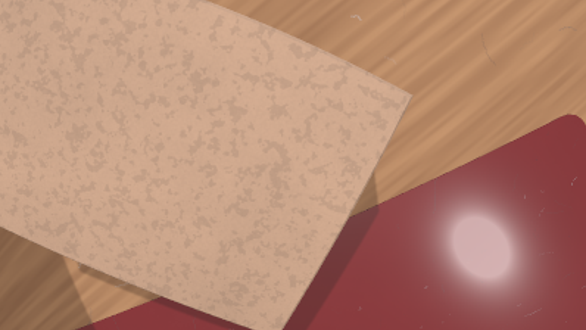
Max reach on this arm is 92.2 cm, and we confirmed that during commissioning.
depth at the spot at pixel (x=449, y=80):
17.6 cm.
